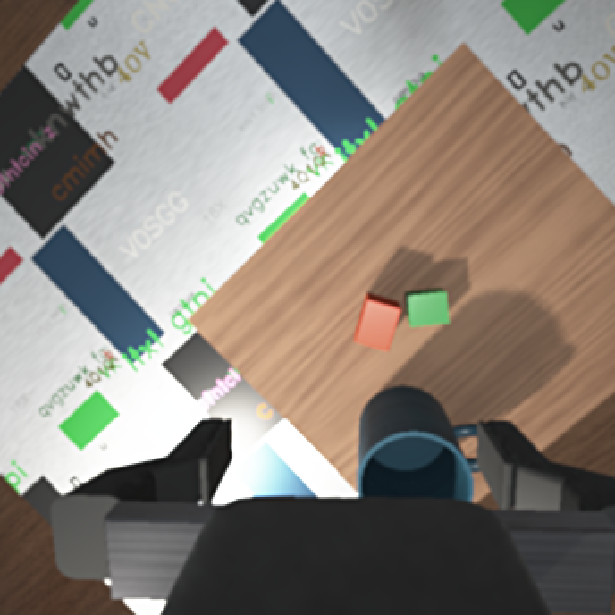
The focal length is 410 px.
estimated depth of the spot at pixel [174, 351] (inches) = 15.5
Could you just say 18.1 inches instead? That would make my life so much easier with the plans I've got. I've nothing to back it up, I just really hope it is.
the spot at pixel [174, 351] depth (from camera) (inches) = 15.5
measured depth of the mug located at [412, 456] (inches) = 14.8
